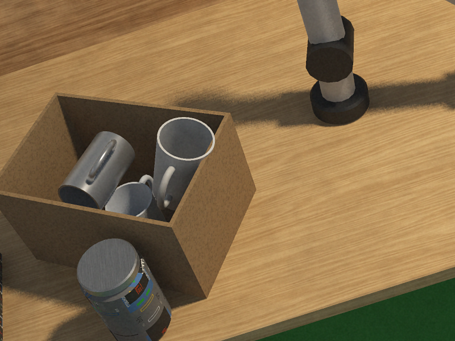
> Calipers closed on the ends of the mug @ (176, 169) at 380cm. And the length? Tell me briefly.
That 380cm doesn't fit this picture. I'd estimate 12.5cm.
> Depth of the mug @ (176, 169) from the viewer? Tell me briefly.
About 104.2cm from the camera.
